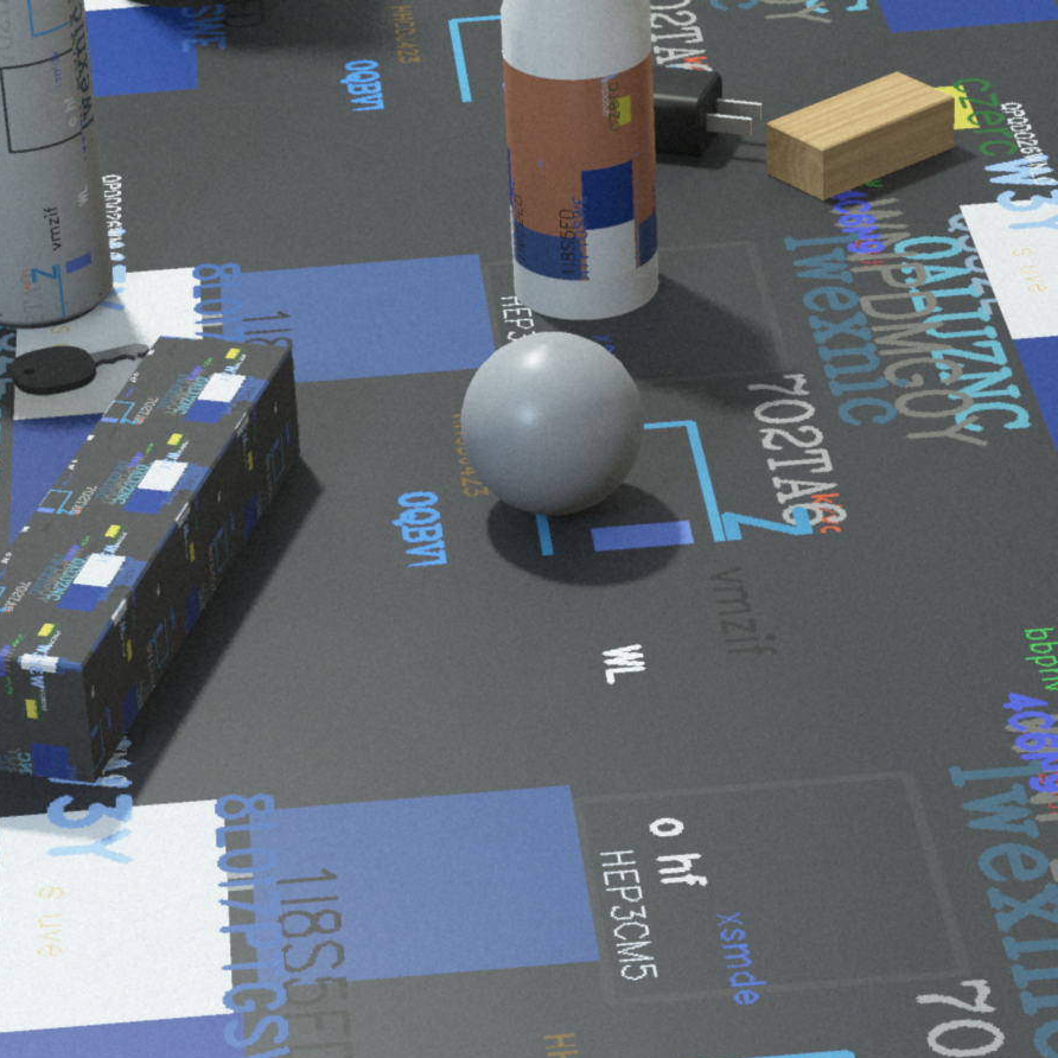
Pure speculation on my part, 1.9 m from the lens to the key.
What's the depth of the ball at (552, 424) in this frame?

1.28 m.

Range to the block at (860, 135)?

1.49 m.

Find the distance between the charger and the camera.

1.51 m.

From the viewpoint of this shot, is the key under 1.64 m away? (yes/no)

Yes.

